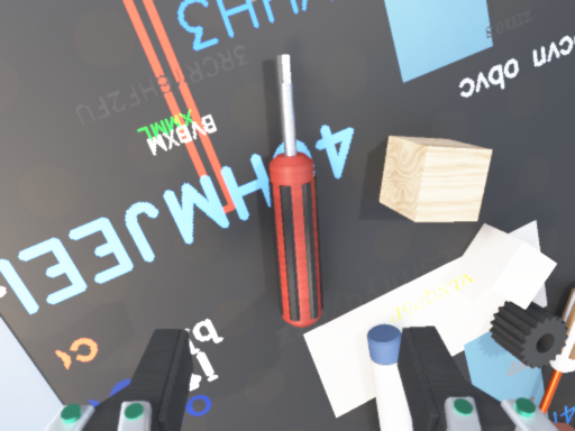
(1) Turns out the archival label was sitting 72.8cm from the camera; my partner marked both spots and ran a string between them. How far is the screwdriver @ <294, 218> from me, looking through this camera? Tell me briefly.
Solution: I'd estimate 17.9cm.
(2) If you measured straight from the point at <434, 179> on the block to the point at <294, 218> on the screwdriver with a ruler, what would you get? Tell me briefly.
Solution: About 5.5cm apart.
